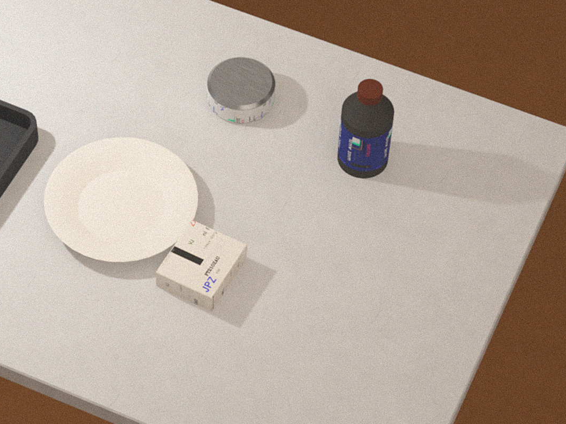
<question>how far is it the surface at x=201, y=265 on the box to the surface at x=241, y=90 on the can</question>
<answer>Roughly 26 cm.</answer>
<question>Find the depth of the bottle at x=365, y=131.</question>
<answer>Close to 221 cm.</answer>
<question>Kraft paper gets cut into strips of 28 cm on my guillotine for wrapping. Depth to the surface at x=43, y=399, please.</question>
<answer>Maybe 316 cm.</answer>
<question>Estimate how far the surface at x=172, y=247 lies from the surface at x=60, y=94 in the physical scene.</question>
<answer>The distance is about 29 cm.</answer>
